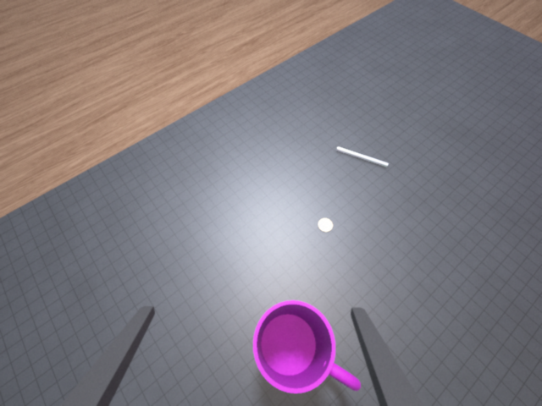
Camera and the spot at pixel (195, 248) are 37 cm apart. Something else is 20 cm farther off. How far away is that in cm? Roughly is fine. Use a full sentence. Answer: That would be 57 cm.
